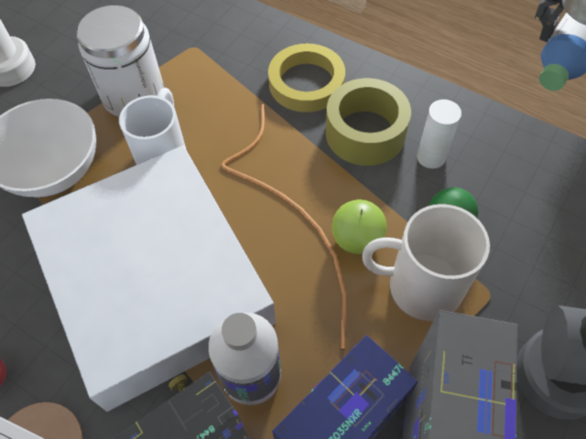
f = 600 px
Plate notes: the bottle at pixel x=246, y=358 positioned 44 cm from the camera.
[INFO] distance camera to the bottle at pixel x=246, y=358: 44 cm
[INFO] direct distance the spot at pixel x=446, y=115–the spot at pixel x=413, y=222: 14 cm
